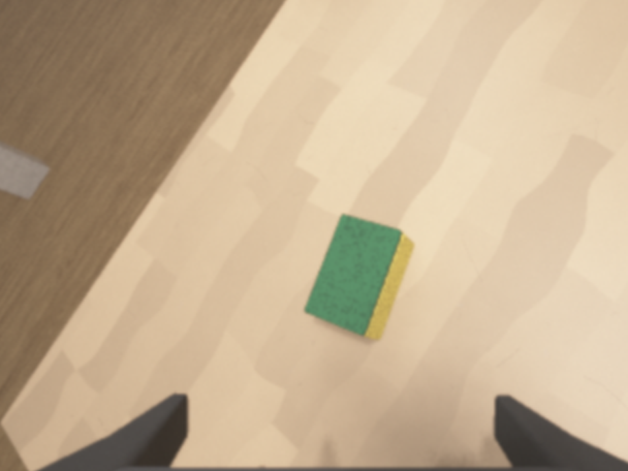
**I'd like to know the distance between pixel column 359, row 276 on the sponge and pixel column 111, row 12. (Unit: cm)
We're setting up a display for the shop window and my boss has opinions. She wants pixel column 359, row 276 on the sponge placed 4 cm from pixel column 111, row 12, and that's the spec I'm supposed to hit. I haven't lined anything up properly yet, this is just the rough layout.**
253 cm

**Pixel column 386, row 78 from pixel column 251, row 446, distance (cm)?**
36 cm

